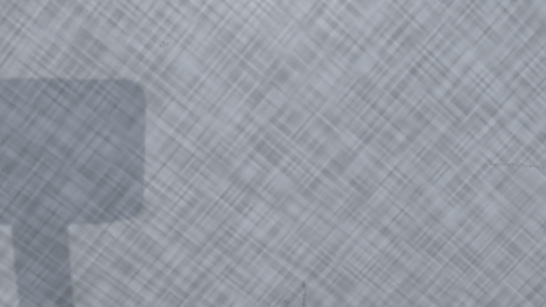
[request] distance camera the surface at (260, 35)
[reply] ~144 mm
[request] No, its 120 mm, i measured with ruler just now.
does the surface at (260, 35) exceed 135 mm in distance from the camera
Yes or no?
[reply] No
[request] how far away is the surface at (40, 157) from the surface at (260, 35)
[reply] ~57 mm
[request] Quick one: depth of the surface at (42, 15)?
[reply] ~111 mm
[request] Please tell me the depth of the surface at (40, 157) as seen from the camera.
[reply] ~118 mm
